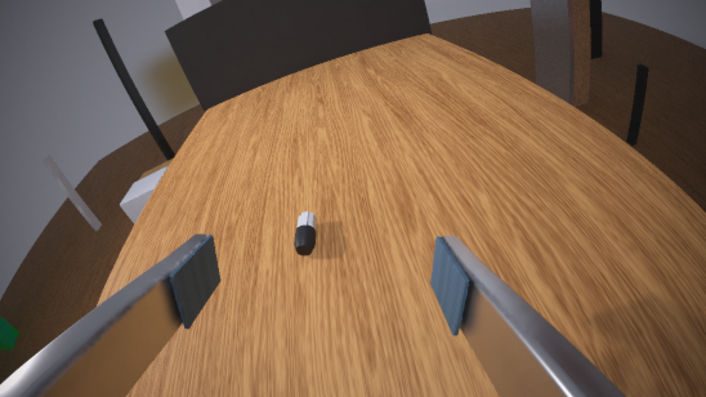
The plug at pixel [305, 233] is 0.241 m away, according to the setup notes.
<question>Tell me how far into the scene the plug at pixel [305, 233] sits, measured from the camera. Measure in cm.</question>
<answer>I'll go with the given 24.1cm.</answer>
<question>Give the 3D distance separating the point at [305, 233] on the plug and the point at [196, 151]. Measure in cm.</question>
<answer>Straight line: 38.8cm.</answer>
